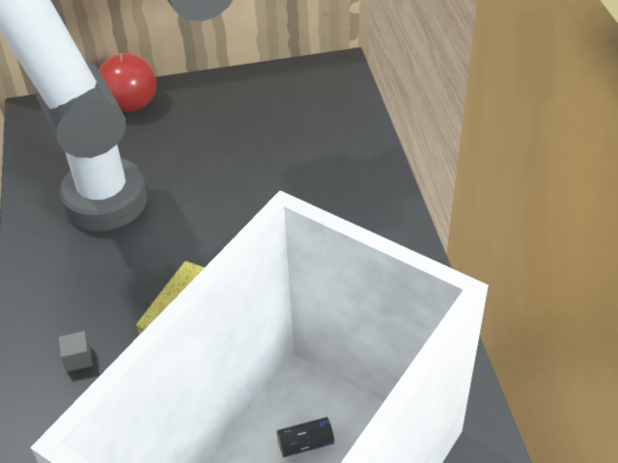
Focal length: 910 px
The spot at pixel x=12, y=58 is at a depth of 120.9cm.
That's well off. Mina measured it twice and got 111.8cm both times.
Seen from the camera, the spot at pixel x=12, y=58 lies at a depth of 111.8cm.
